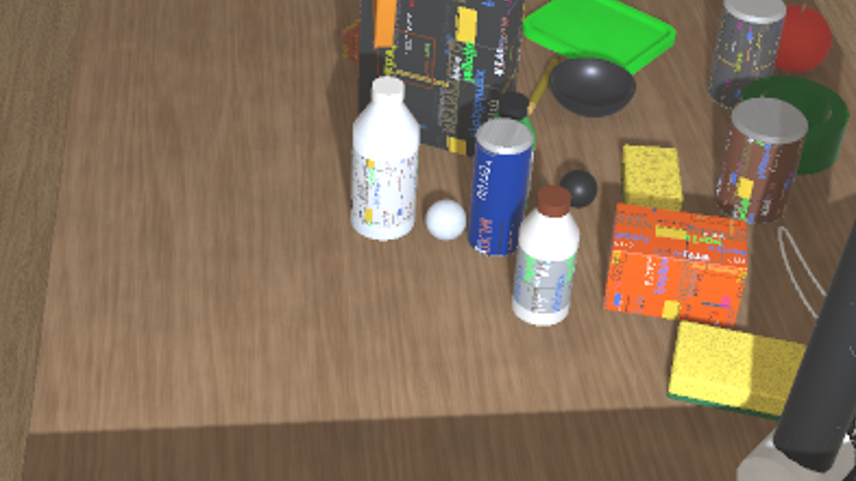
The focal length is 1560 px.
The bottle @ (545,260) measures 0.05m across.
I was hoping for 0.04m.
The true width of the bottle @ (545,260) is 0.05m.
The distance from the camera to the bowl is 1.73m.
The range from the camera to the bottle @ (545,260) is 1.38m.
